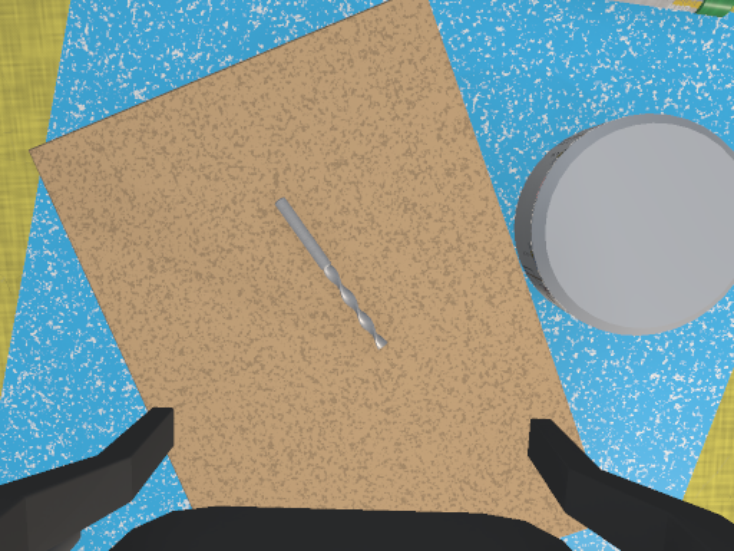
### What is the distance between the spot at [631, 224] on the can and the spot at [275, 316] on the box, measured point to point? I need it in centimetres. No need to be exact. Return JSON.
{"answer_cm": 14}

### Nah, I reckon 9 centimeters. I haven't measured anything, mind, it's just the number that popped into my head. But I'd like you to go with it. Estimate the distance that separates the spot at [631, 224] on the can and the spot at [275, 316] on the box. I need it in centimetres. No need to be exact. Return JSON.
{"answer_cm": 14}

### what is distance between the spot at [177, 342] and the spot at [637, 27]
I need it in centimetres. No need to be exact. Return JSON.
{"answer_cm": 22}

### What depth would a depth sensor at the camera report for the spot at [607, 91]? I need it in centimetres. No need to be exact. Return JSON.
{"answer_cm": 23}

